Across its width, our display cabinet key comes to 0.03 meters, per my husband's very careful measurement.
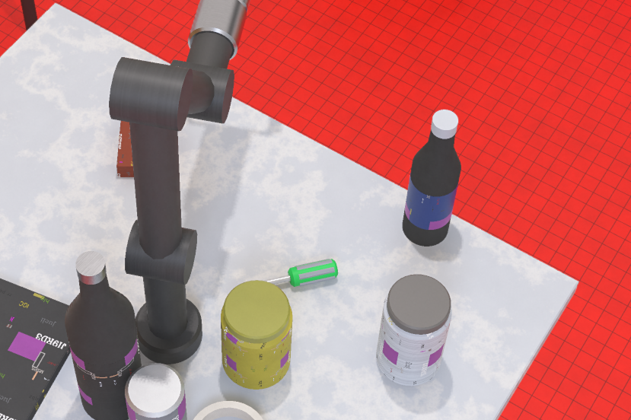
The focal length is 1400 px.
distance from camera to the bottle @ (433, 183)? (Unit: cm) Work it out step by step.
Real size ≈ 5.8 cm
Opposite edges: (410, 173), (457, 182)
Apparent size = √((457 − 410)² + (182 − 173)²) = 48 px
Depth = focal length × real size ÷ apparent size = 1400 × 5.8 ÷ 48 = 169.2 cm
